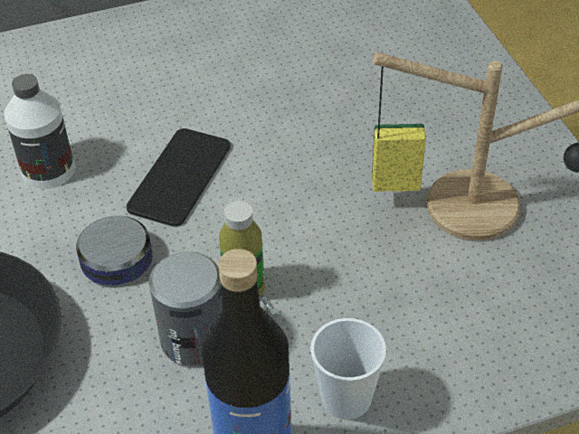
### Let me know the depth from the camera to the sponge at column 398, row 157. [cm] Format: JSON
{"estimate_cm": 118.9}

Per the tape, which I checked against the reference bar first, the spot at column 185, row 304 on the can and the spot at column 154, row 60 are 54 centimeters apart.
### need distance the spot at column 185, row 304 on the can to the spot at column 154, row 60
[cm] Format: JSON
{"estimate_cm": 54}

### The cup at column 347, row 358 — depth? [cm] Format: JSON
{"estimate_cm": 107.1}

